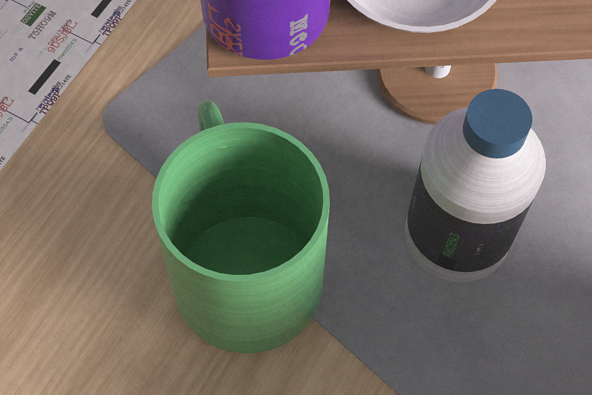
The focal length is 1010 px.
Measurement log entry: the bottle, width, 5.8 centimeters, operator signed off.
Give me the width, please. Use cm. The width of the bottle is 5.8 centimeters.
